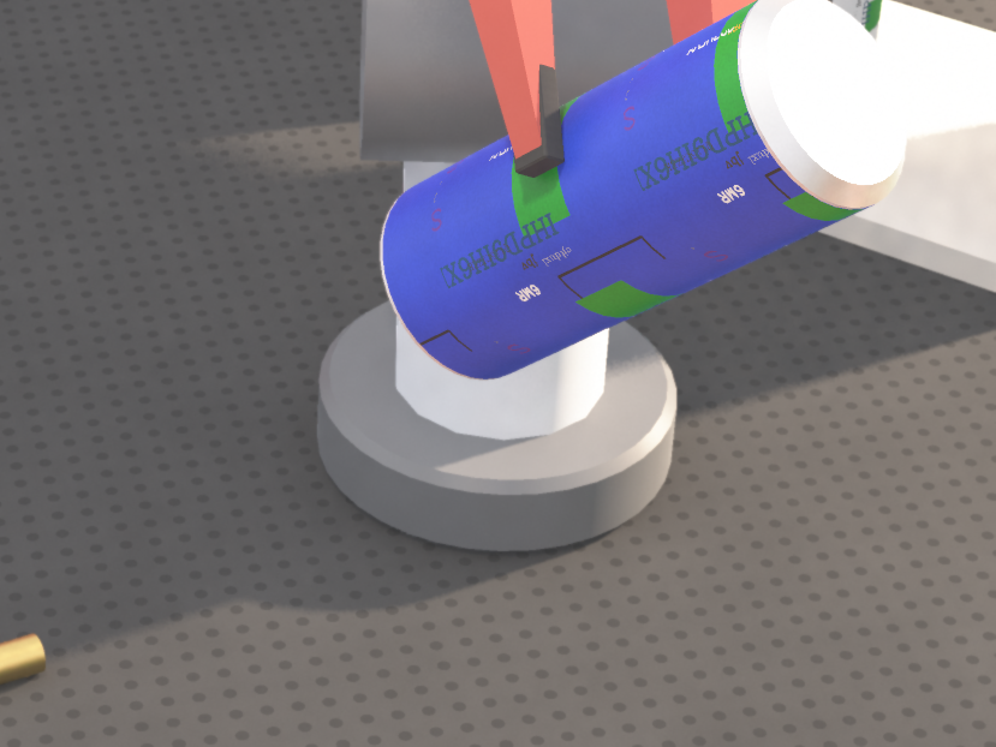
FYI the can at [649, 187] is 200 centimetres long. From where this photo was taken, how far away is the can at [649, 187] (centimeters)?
73.7 centimetres
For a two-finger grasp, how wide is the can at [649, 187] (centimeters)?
5.2 centimetres
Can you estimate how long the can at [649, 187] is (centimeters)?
It looks closer to 13.9 centimetres, so I'd double-check that 200 centimetres.
